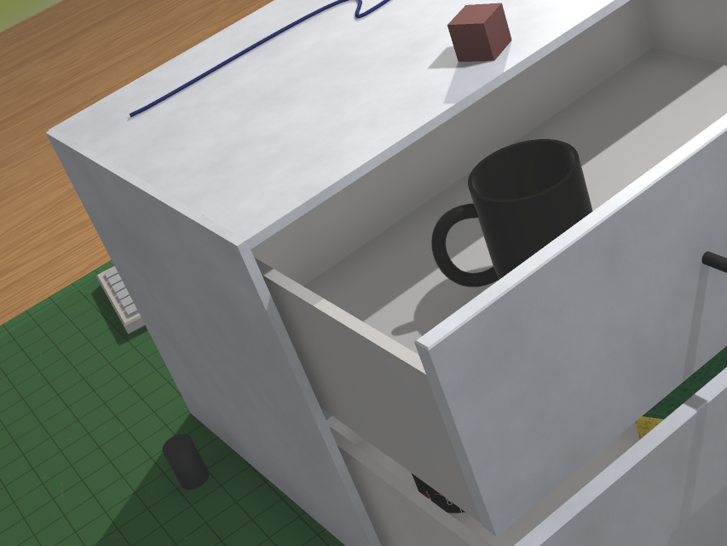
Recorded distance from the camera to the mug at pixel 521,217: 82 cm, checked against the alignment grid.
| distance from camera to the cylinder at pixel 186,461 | 107.9 cm |
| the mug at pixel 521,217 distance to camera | 82 cm |
